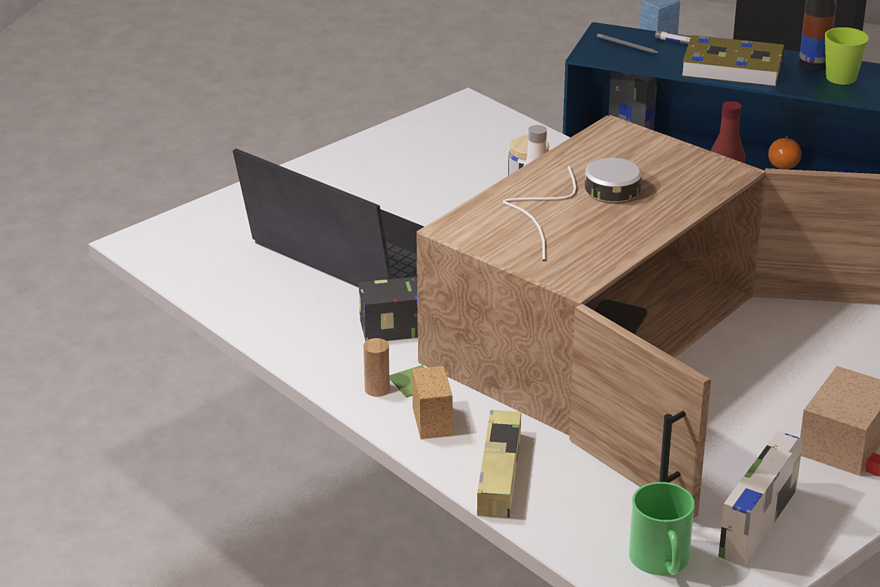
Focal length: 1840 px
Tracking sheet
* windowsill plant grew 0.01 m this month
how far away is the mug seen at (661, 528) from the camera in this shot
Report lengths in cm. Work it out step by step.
Actual span ≈ 12.0 cm
Edge pixels: (658, 575), (664, 483)
Apparent span = √((664 - 658)² + (575 - 483)²) = 92 px
Depth = focal length × actual span / apparent span = 1840 × 12.0 / 92 = 240.0 cm
